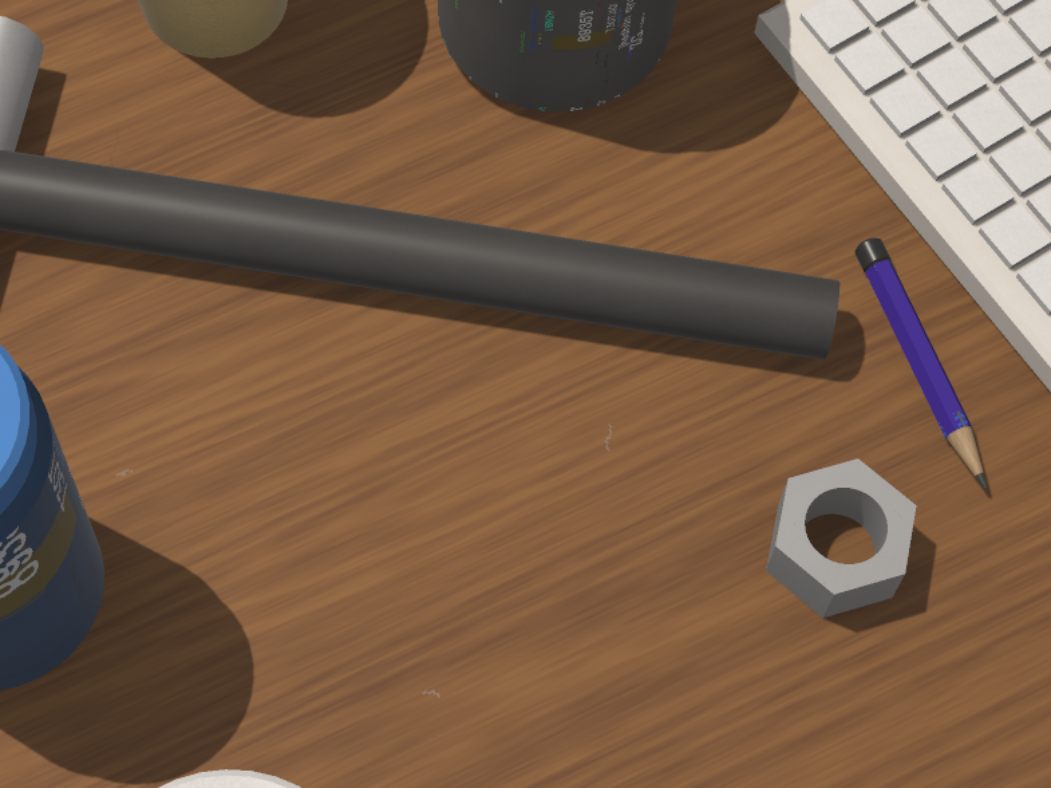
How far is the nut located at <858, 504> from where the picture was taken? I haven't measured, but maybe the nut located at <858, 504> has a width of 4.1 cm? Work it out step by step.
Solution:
Physical size ≈ 4.0 cm
Opposite edges: (774, 525), (908, 551)
Size in the image = sqrt((908 - 774)^2 + (551 - 525)^2) = 136 px
Focal length ≈ 2200 px
Depth = focal length * physical size / size in the image = 2200 * 4.0 / 136 = 64.7 cm
